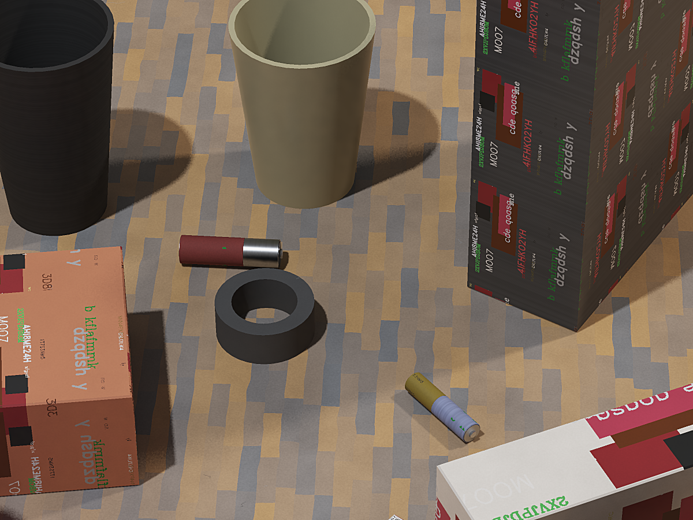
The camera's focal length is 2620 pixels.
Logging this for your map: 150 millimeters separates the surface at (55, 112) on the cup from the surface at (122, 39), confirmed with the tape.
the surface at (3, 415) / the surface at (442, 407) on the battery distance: 159 millimeters
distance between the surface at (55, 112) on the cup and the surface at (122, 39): 150 millimeters
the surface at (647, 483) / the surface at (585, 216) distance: 110 millimeters
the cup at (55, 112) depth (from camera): 979 millimeters
